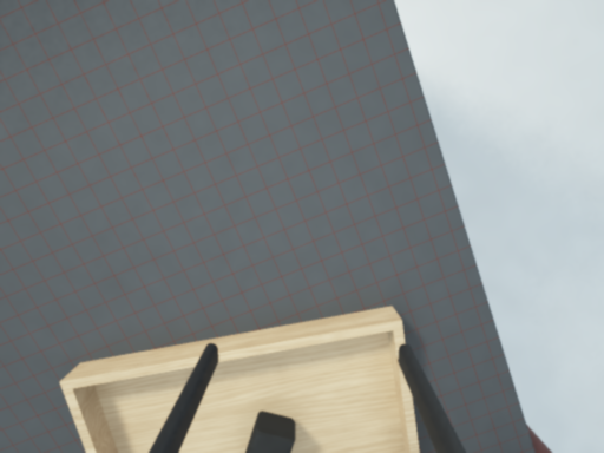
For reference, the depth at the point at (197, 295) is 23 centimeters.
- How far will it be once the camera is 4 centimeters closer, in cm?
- 19 centimeters
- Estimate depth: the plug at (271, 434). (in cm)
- 23 centimeters
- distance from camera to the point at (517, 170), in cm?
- 113 centimeters
